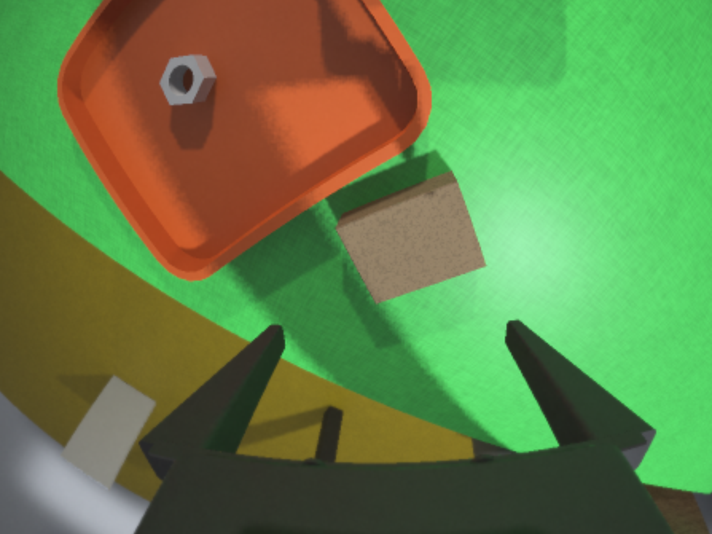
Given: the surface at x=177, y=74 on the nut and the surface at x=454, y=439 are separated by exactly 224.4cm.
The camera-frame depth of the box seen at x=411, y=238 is 27.3cm.
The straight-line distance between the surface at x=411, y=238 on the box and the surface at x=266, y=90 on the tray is 17.2cm.
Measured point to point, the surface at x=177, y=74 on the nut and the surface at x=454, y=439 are 224.4cm apart.
